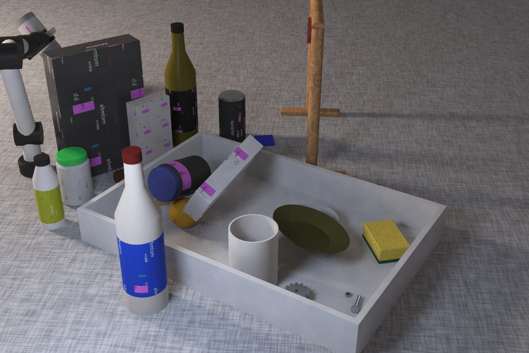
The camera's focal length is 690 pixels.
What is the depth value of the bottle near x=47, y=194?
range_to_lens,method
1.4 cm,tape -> About 1.35m, going by the photo. Is 1.4 cm a typo?
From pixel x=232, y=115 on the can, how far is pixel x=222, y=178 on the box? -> roughly 0.38m
